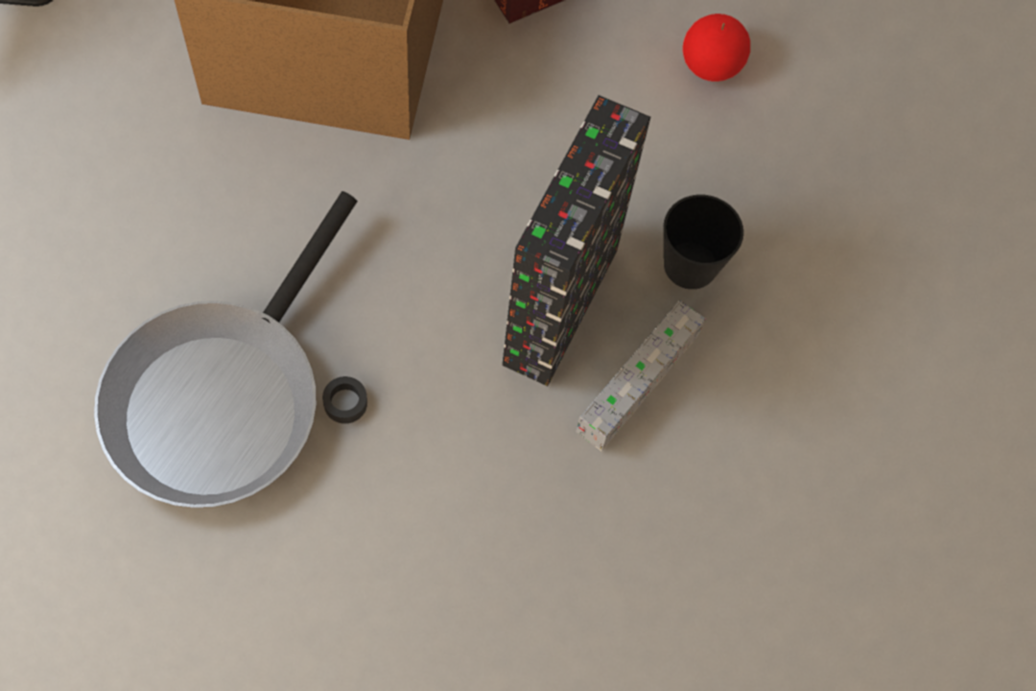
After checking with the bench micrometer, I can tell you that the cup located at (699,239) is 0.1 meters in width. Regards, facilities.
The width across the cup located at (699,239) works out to 0.1 meters.
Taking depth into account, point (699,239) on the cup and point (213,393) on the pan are 0.57 meters apart.
